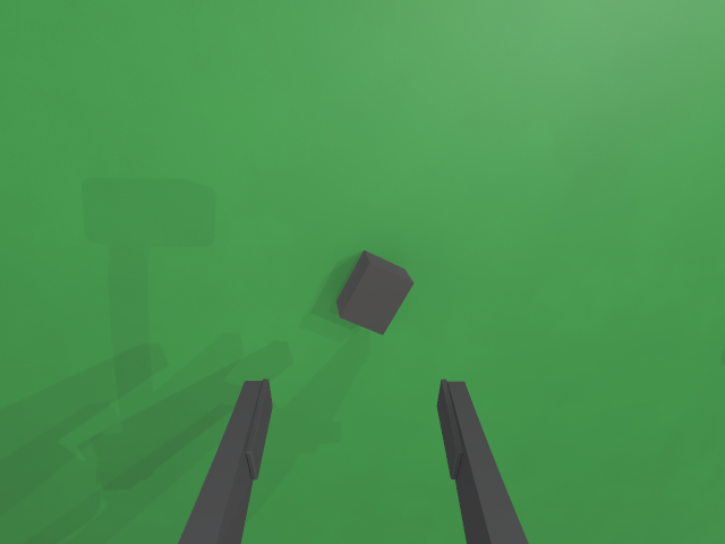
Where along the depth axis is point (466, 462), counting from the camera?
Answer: Approx. 12.1 cm
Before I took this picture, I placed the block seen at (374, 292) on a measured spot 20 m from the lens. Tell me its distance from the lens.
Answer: 20 m can't be right. It looks like about 20.1 cm.
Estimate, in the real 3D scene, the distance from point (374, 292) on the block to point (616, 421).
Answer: Approx. 20.3 cm
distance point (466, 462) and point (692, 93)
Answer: Approx. 21 cm
